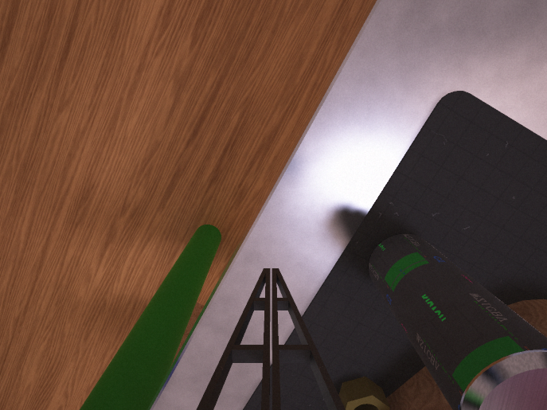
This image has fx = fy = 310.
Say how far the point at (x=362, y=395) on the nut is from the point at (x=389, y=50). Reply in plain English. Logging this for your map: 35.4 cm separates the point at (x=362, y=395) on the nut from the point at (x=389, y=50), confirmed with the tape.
No need to estimate: it's 35.4 cm.
